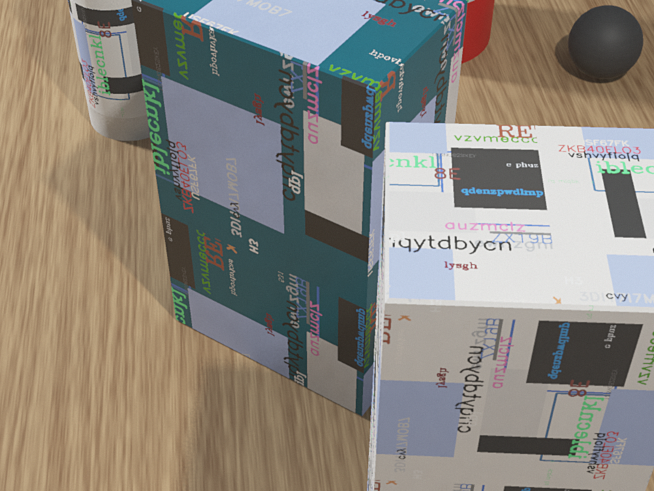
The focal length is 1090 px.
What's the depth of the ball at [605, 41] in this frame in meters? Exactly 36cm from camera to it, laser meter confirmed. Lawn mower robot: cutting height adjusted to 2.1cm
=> 0.36 m.
